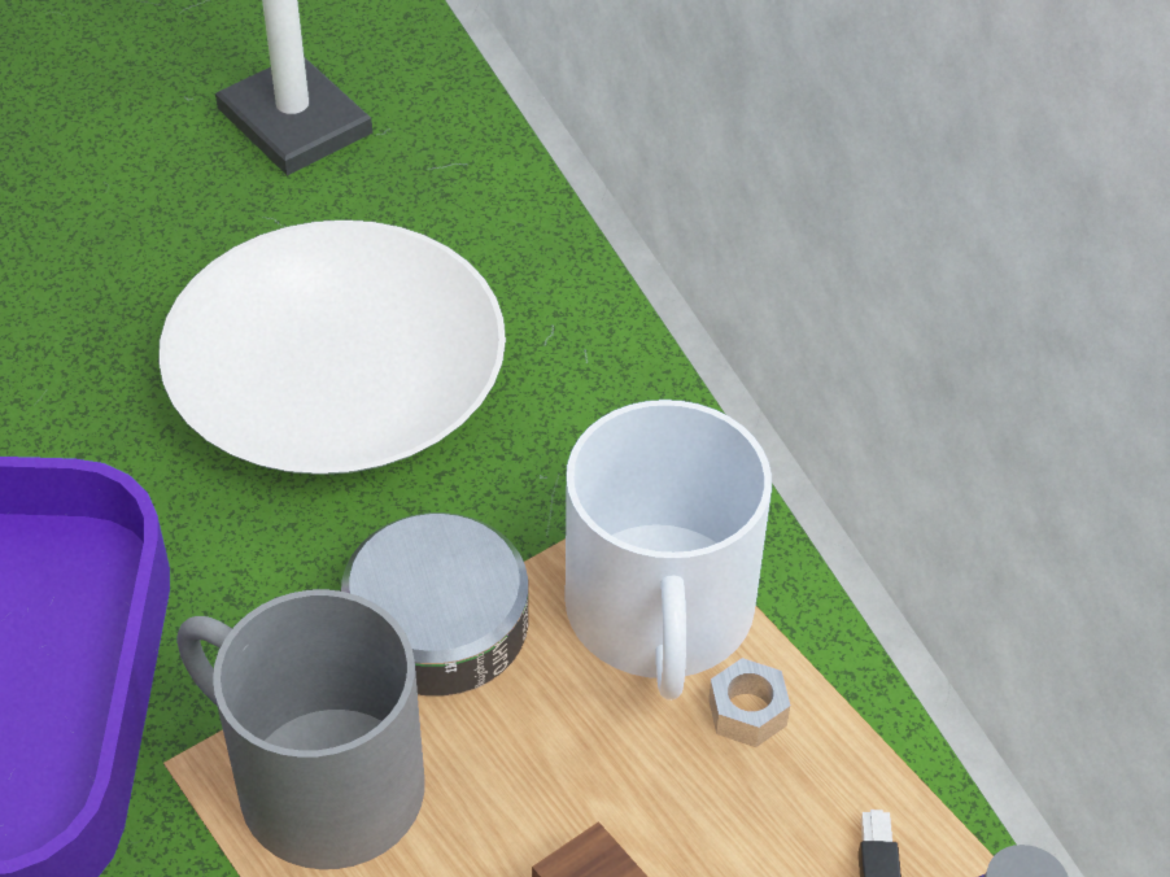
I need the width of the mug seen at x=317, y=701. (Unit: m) 0.078 m
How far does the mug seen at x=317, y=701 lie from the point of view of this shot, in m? 0.909 m
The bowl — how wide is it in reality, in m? 0.172 m
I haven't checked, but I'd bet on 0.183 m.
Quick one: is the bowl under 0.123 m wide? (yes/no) no
